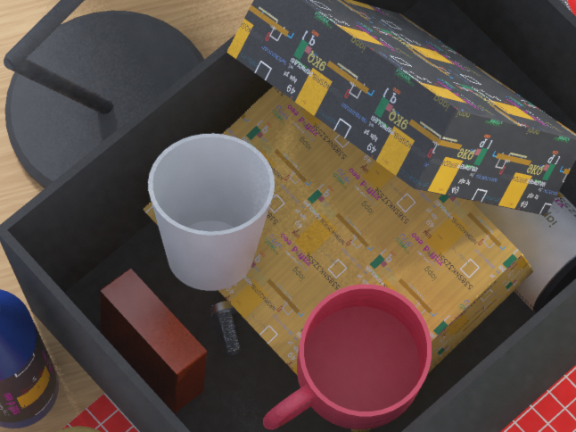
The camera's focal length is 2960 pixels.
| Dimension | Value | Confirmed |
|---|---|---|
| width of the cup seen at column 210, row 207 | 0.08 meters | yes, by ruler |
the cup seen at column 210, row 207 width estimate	0.08 meters.
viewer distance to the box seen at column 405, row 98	1.88 meters.
